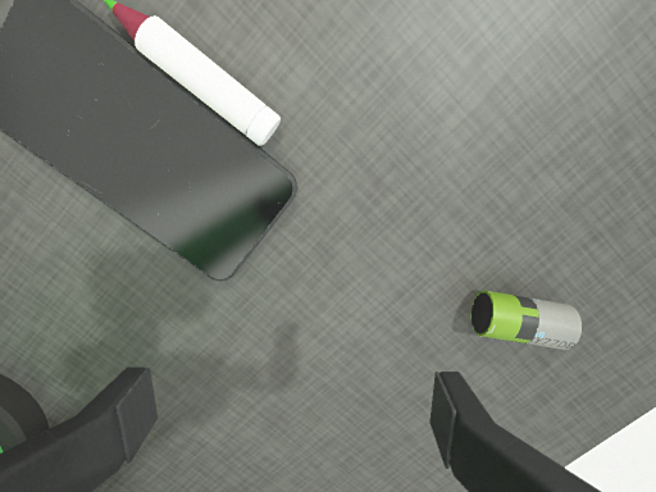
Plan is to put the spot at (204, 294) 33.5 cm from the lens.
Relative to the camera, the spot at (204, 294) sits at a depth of 21.7 cm.
